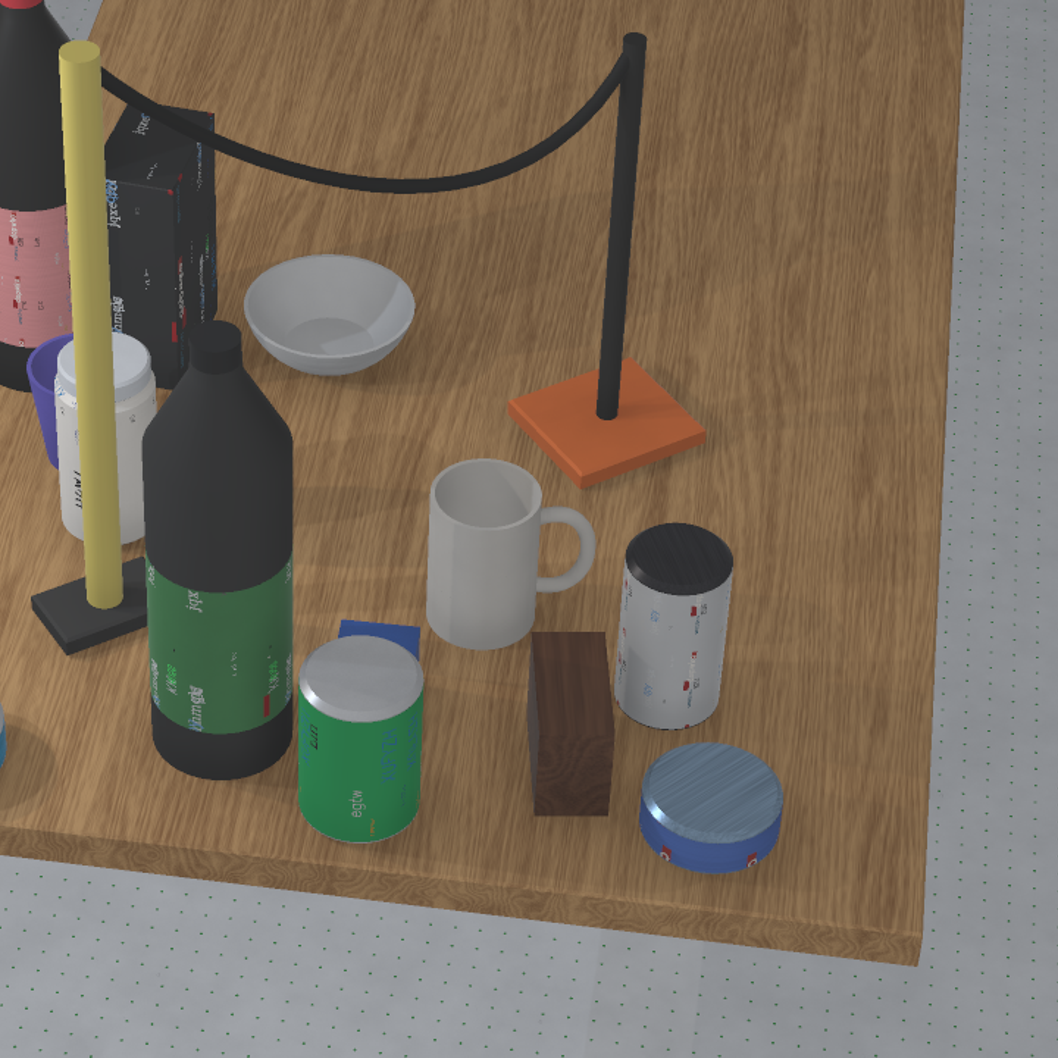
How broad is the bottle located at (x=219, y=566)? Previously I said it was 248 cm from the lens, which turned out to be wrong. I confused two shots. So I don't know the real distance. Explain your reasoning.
Distance from the camera ≈ 206.5 cm
Opposite edges: (146, 550), (291, 550)
Apparent size = 291 − 146 = 145 px
Focal length ≈ 3510 px
Real size = distance from the camera × apparent size ÷ focal length = 206.5 × 145 ÷ 3510 = 8.5 cm
